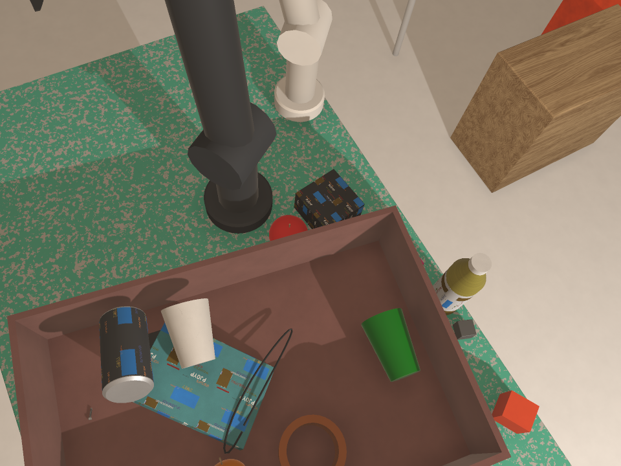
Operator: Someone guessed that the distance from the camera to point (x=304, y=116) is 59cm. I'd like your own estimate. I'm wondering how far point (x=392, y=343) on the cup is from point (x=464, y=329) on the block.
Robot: Around 14.5cm
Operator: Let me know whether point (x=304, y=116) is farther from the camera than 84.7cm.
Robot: Yes
